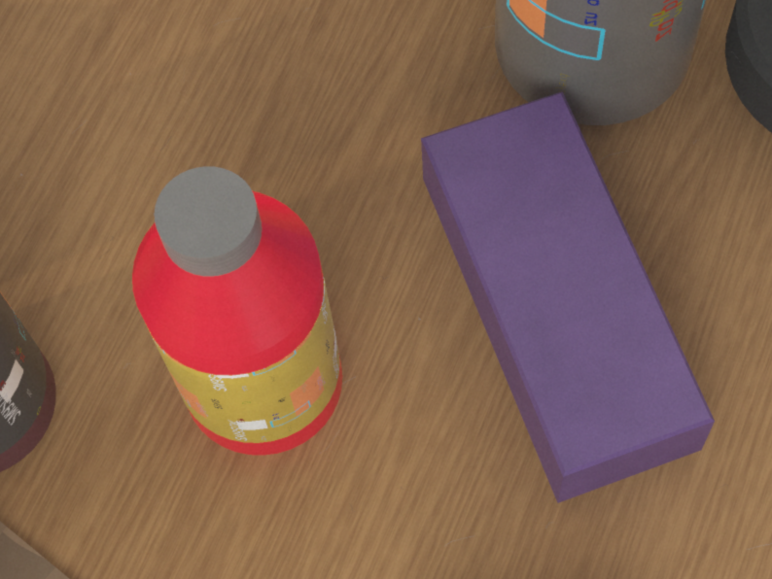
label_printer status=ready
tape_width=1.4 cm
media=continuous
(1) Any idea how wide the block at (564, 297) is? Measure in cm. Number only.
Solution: 6.1
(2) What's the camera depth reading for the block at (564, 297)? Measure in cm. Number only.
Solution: 56.2
